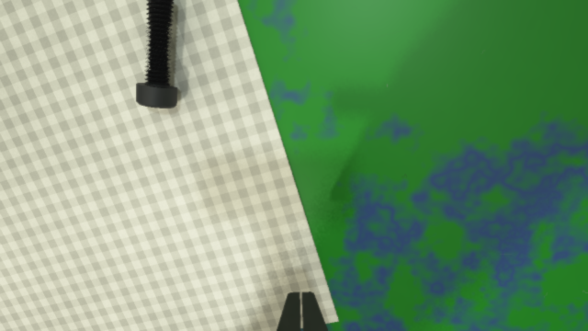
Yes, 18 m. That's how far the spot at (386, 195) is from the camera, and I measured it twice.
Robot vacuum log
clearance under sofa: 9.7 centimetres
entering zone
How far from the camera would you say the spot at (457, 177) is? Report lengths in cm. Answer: 16.9 centimetres.
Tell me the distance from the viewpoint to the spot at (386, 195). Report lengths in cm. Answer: Roughly 17.5 centimetres. The 18 m figure must have the wrong number or unit.
